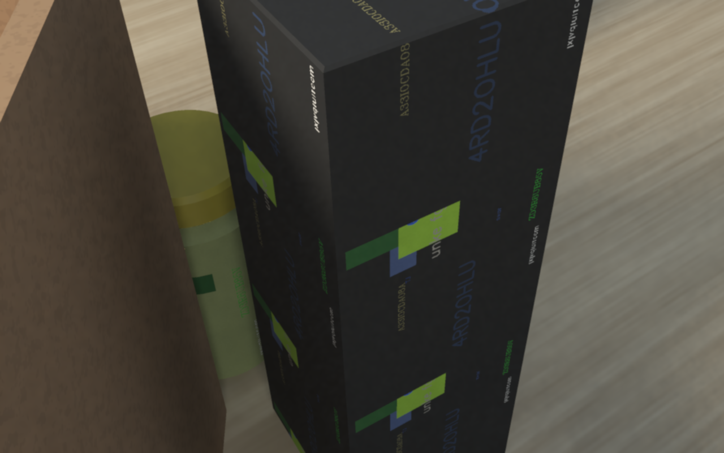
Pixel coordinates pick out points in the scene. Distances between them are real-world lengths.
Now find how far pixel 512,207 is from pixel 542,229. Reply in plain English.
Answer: Straight-line distance, pixel 542,229 to pixel 512,207: 2 cm.
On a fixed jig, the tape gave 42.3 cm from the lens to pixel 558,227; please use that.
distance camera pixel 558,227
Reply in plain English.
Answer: Pixel 558,227 sits 42.3 cm from the camera.
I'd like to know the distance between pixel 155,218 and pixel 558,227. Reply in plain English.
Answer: Going straight from pixel 155,218 to pixel 558,227 covers 24.6 cm.
